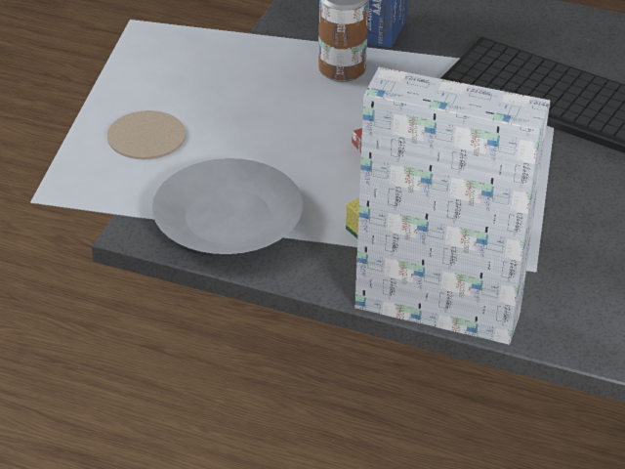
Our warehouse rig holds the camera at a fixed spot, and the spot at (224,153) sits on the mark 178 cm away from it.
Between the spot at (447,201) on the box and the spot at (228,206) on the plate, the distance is 34 cm.
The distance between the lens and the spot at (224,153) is 178 cm.
